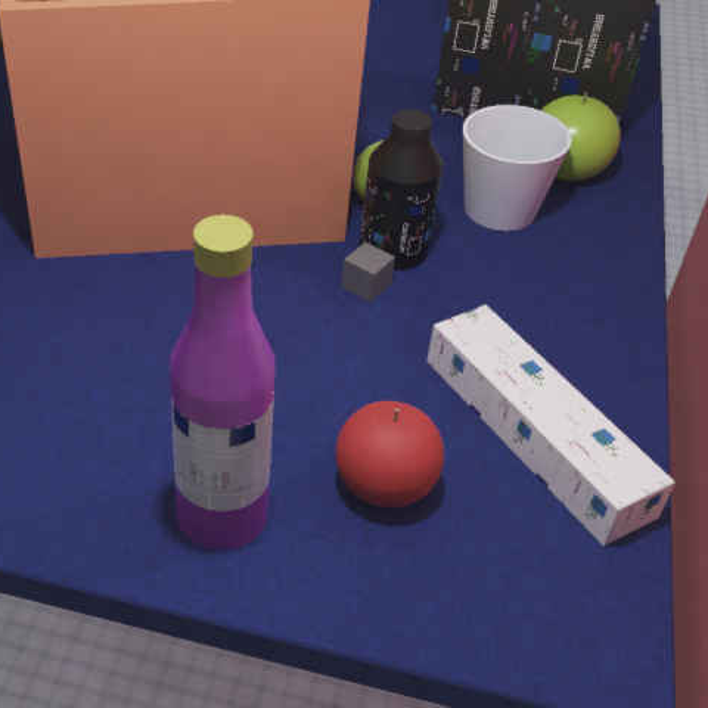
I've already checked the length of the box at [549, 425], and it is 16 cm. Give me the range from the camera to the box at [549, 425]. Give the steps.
Real size ≈ 16.0 cm (as stated)
Opposite edges: (445, 320), (647, 522)
Size in the image = sqrt((647 - 445)^2 + (522 - 320)^2) = 286 px
Focal length ≈ 1080 px
Depth = focal length * real size / size in the image = 1080 * 16.0 / 286 = 60.4 cm
